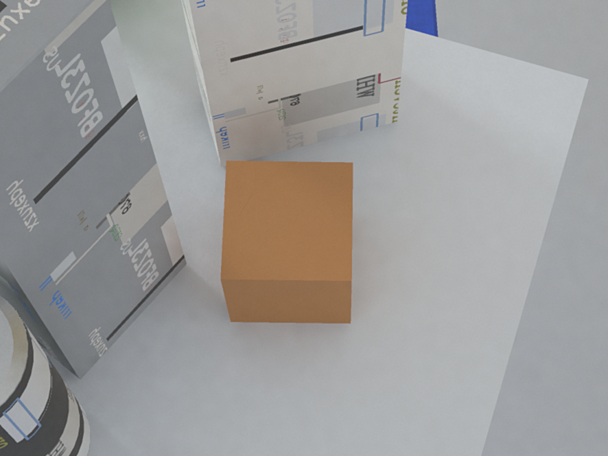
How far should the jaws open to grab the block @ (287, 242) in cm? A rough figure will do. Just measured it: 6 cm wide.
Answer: 6 cm.
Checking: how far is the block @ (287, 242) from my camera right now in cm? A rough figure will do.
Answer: 61 cm.
